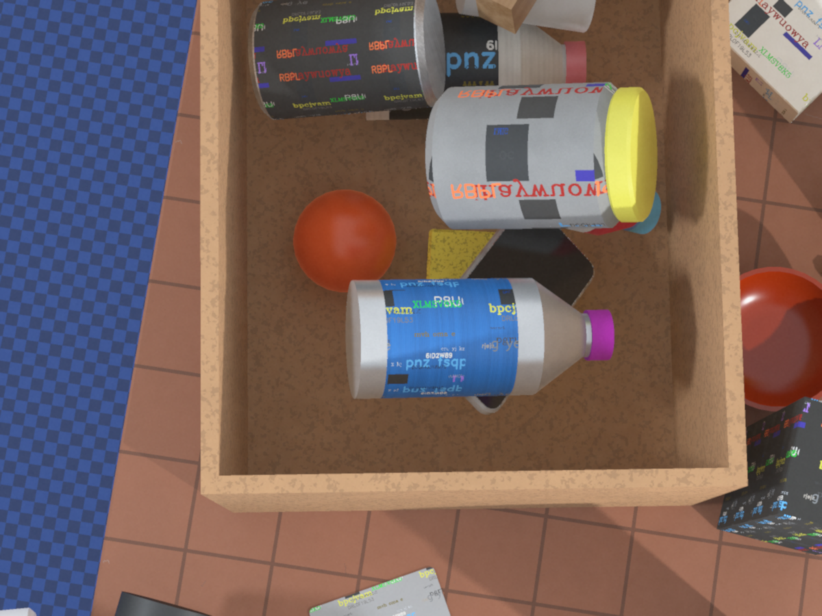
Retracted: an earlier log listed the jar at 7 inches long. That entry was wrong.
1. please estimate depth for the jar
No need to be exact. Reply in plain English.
Maybe 46 inches.
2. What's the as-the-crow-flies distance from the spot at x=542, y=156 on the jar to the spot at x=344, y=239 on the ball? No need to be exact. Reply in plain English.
The distance is about 7 inches.
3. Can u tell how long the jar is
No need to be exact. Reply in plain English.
Roughly 5 inches.
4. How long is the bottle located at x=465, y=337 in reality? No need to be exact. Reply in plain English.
Looks like 6 inches.
